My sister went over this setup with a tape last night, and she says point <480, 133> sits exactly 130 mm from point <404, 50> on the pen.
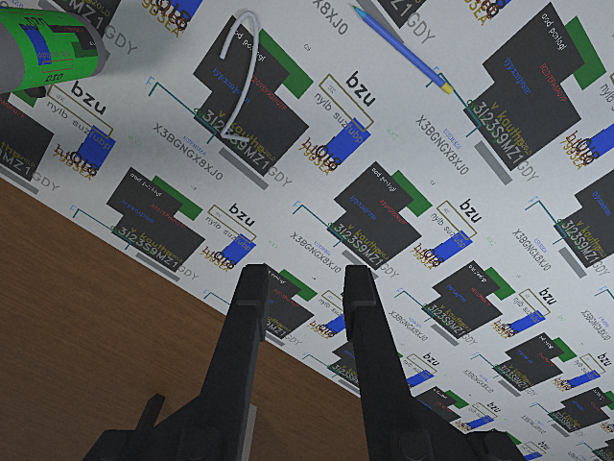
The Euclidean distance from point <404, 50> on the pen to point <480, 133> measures 130 mm.
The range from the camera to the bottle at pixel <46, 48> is 256 mm.
